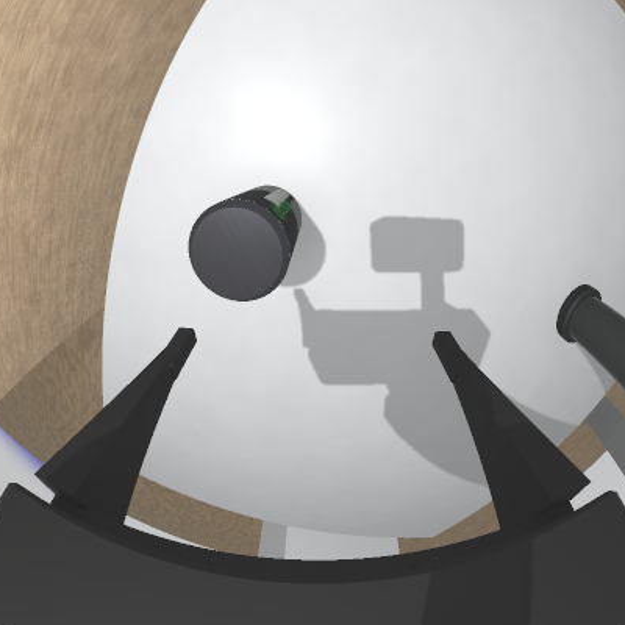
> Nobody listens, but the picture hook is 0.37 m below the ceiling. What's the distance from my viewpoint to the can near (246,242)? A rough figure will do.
~0.17 m
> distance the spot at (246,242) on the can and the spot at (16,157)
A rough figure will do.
~0.56 m
